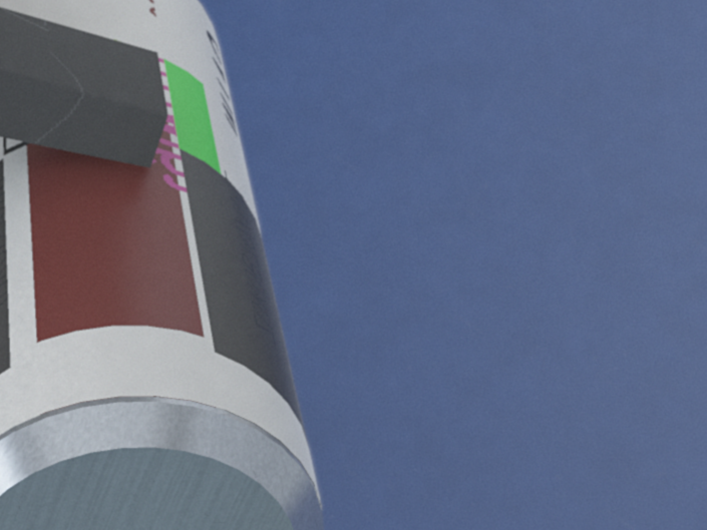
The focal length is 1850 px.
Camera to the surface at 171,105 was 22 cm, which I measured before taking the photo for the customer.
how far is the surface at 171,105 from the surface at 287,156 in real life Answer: 96.3 cm
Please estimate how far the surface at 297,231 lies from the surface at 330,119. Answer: 11.1 cm
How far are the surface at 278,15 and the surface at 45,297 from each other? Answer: 112 cm
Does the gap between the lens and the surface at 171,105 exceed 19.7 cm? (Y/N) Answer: Y
